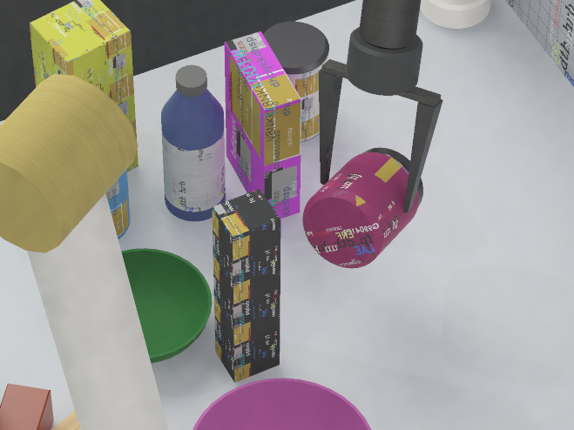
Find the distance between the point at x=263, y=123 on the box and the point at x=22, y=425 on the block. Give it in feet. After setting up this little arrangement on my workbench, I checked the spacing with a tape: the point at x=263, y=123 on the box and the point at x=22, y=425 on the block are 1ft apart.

It's 1ft.

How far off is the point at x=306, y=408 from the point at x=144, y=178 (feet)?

Straight line: 0.9ft.

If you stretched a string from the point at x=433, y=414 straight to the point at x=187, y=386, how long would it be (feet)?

It comes to 0.6ft.

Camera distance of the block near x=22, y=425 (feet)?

The camera is 6ft from the block near x=22, y=425.

